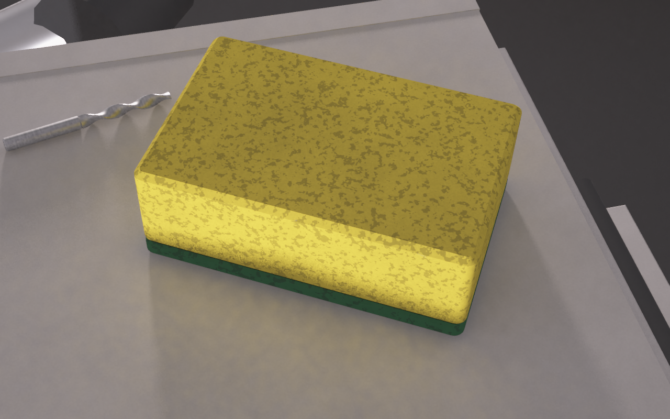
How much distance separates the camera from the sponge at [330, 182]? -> Approx. 33.7 cm.
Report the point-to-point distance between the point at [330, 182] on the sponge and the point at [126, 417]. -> Approx. 9.5 cm.
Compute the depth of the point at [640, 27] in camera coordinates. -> Approx. 235.2 cm.
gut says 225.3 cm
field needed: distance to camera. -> Approx. 235.2 cm.
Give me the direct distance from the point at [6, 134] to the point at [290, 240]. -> Approx. 13.3 cm.
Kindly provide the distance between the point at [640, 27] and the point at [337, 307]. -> Approx. 214.9 cm.
